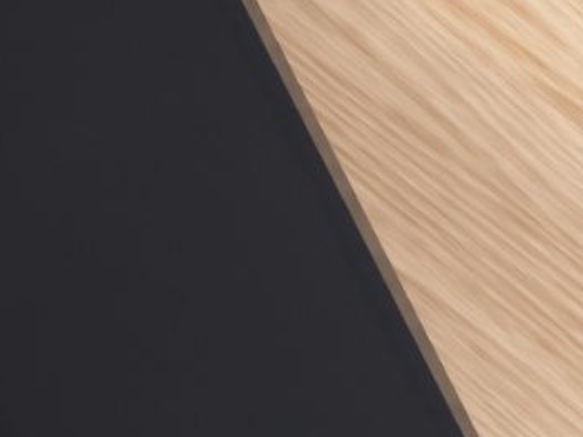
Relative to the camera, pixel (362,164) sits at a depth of 42.1 inches.
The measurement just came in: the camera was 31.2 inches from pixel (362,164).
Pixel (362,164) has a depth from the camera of 31.2 inches.
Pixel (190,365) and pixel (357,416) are 1.6 inches apart.
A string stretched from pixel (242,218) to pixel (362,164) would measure 7.5 inches.
